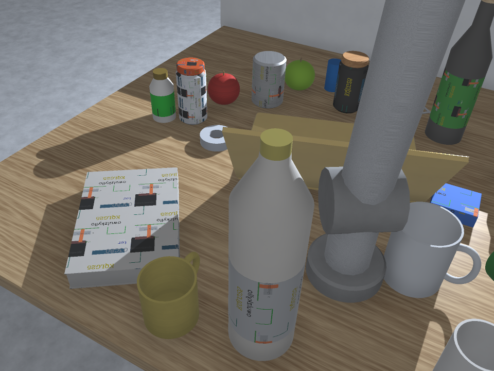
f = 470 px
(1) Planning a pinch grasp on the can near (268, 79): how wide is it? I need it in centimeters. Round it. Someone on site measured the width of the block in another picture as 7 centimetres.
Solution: approx. 7 centimetres
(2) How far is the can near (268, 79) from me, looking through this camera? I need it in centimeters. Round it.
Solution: approx. 103 centimetres
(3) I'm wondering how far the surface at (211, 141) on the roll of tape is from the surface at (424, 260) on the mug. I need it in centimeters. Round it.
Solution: approx. 48 centimetres
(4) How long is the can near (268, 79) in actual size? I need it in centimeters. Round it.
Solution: approx. 12 centimetres
